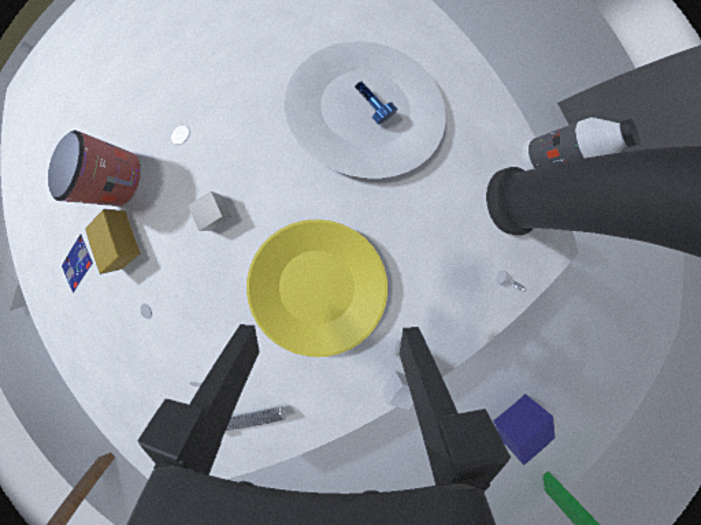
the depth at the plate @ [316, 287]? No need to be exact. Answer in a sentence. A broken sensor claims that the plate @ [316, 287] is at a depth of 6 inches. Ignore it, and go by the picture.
The distance between the lens and the plate @ [316, 287] is 11 inches.
